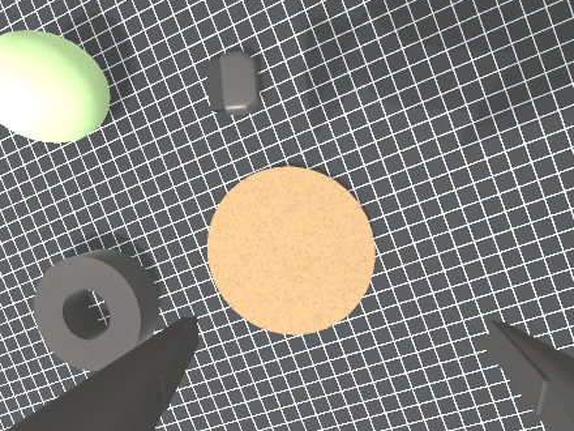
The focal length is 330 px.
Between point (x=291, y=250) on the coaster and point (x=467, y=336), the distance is 113 mm.
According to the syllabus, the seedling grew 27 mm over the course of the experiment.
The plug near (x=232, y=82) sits 183 mm from the camera.
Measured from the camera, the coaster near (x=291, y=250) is 195 mm away.
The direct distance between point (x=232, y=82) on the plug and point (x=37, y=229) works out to 168 mm.
